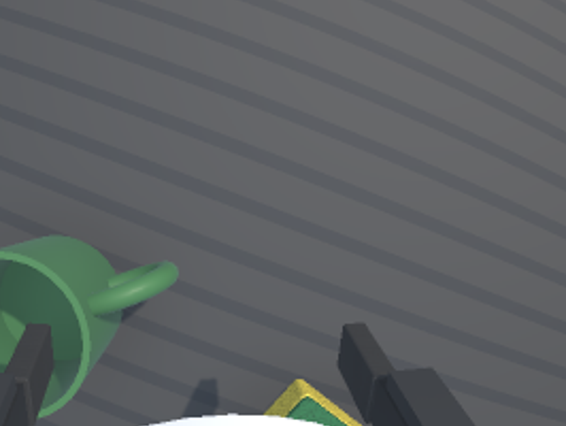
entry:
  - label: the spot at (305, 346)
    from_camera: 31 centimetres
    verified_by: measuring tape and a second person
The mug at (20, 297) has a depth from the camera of 28 centimetres.
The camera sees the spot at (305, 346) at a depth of 31 centimetres.
